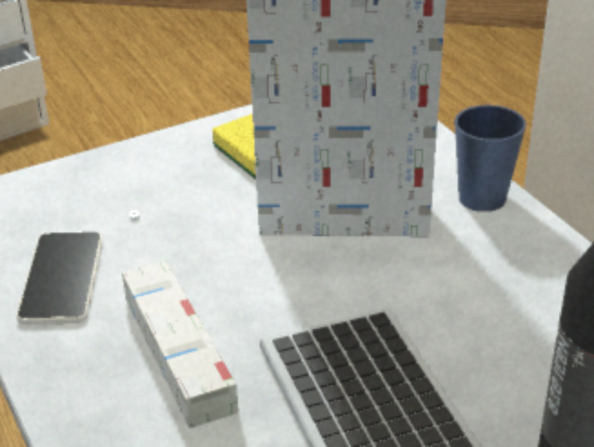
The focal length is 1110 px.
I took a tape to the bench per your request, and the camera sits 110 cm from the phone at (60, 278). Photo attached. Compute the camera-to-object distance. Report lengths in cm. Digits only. 110
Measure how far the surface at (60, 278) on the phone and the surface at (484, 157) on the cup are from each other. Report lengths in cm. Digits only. 44.4
